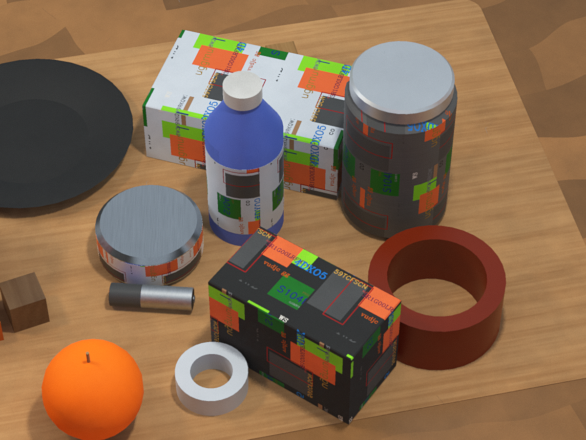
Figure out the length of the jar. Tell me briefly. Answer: The overall length of the jar works out to 0.5 ft.
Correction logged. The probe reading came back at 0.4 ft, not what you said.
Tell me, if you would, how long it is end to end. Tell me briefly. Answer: The span of the jar along its longest direction is 0.4 ft.
